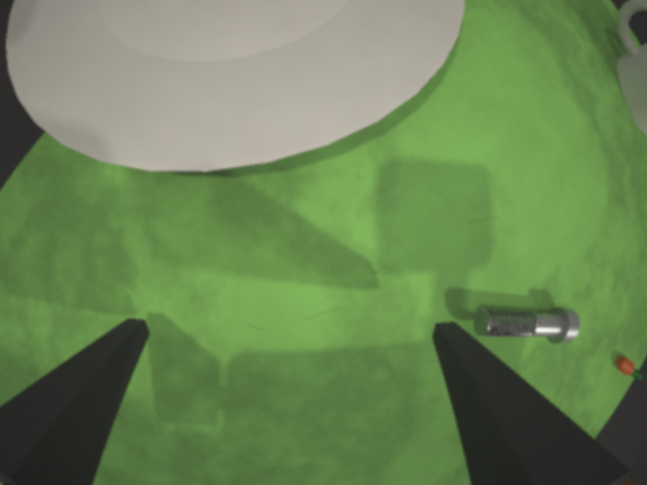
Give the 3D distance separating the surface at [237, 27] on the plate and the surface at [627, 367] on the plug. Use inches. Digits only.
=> 12.2
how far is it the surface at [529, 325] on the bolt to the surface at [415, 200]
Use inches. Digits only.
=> 3.1
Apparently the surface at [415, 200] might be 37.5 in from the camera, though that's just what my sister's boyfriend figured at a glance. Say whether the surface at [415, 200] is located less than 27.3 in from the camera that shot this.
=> yes
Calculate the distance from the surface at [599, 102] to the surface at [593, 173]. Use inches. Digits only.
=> 2.2
